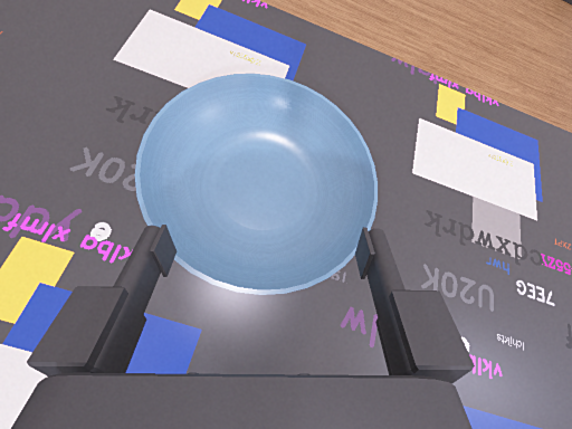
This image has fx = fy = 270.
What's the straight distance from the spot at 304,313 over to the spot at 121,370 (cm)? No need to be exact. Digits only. 13
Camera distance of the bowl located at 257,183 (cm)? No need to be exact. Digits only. 24
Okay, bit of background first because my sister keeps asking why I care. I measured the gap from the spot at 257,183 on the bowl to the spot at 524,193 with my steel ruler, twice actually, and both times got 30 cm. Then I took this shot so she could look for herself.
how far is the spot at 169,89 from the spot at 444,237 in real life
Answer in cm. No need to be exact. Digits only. 30
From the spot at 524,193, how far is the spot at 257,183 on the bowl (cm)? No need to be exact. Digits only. 30
